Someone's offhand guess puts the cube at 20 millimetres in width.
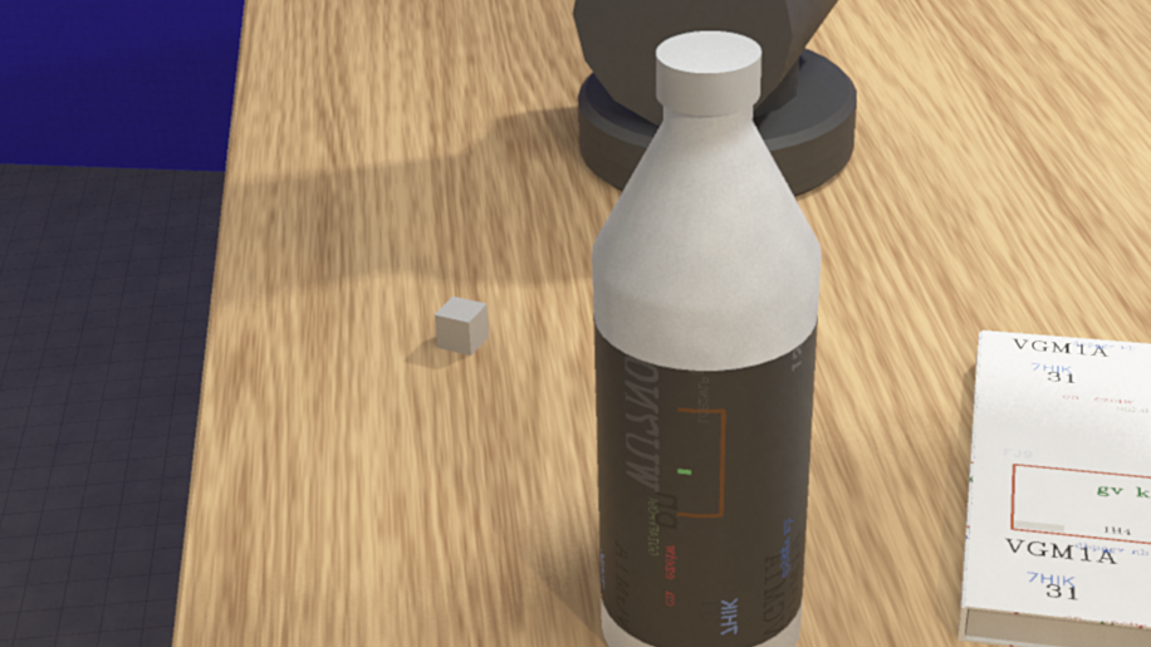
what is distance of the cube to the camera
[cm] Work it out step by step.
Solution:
Real size: about 2.4 cm
Endpoints: (435, 320), (488, 331)
Apparent size = sqrt((488 - 435)^2 + (331 - 320)^2) = 54 px
Focal length: about 1840 px
Distance from the camera = focal length * real size / apparent size = 1840 * 2.4 / 54 = 81.8 cm
